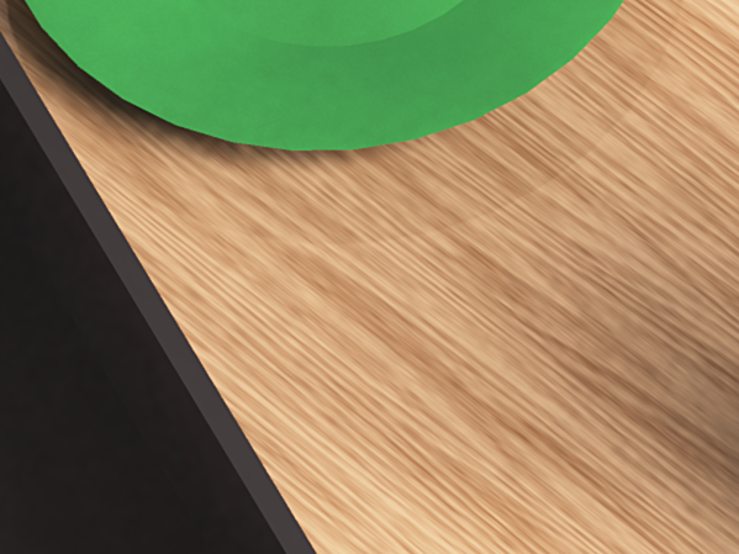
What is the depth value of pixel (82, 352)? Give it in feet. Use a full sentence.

Pixel (82, 352) has a depth from the camera of 4.5 feet.

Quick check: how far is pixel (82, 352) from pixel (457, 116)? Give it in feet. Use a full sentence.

The direct distance between pixel (82, 352) and pixel (457, 116) works out to 0.4 feet.

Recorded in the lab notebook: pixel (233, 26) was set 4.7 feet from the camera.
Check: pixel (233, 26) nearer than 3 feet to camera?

no

